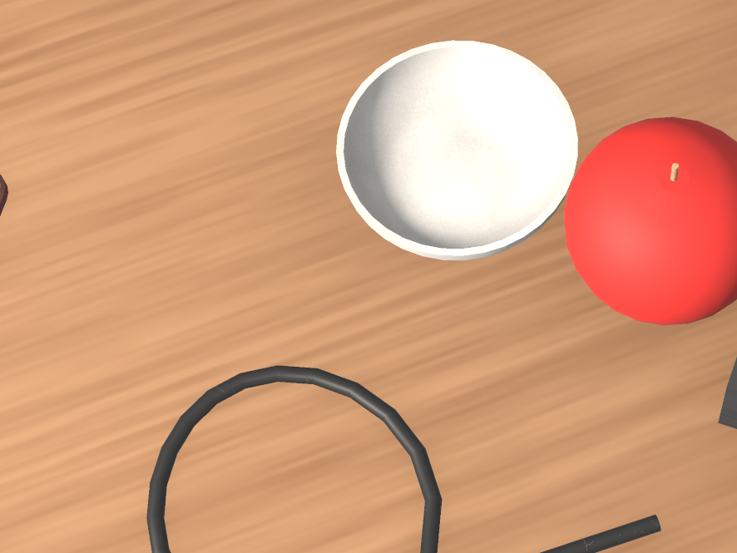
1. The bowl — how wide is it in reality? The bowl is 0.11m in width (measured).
0.11m.
